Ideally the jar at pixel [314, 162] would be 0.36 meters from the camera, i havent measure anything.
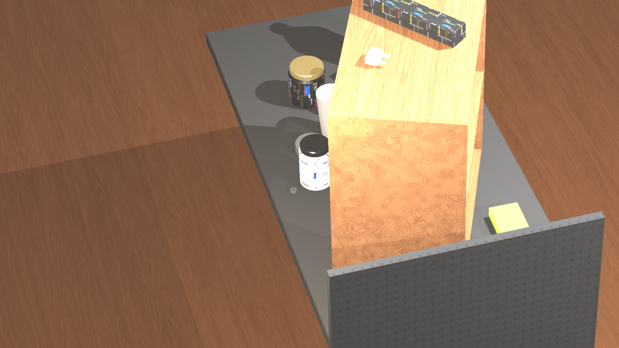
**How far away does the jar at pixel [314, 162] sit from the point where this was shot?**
The jar at pixel [314, 162] sits about 4.69 meters away.

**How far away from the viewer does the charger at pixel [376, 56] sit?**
It's about 4.33 meters away.

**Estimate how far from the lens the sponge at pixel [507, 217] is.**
Close to 4.63 meters.

